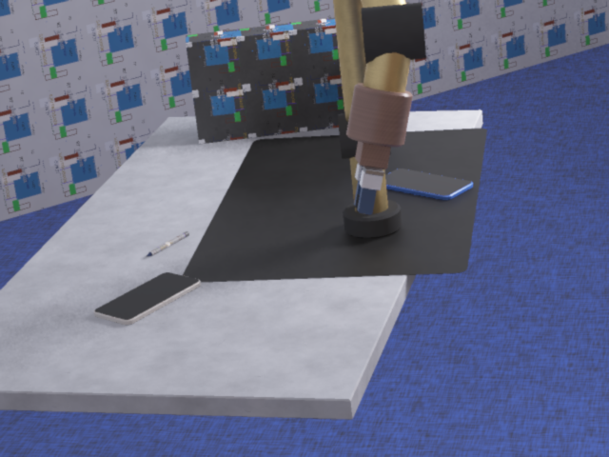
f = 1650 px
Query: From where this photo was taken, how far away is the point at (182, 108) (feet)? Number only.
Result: 18.9
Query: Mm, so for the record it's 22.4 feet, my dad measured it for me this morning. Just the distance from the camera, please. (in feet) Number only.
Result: 22.4
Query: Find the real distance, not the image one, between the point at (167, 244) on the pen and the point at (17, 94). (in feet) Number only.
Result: 11.4
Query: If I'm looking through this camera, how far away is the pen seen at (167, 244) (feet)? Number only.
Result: 10.2
